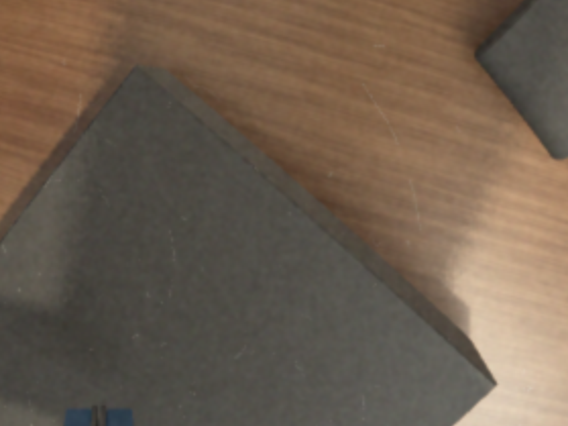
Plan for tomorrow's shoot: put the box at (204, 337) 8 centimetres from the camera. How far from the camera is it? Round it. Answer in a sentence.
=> The camera depth at the box at (204, 337) is 16 centimetres.
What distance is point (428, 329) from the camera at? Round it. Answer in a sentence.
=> The z-distance from the camera to point (428, 329) is 16 centimetres.
